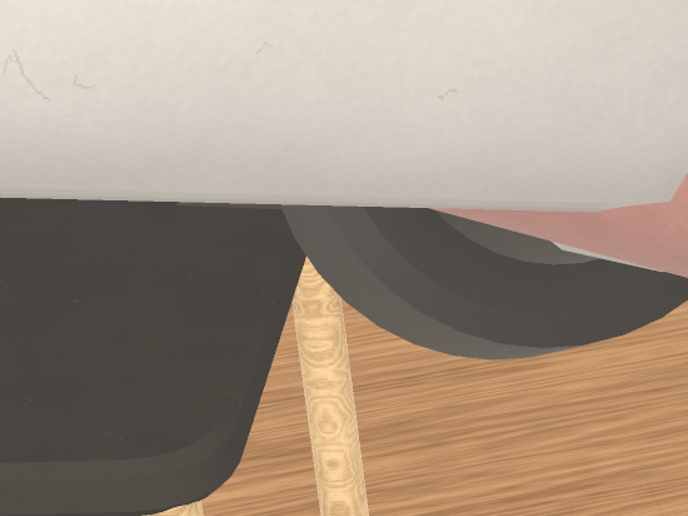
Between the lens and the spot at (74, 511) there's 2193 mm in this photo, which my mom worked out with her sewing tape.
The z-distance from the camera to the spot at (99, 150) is 405 mm.
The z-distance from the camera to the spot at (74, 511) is 2193 mm.
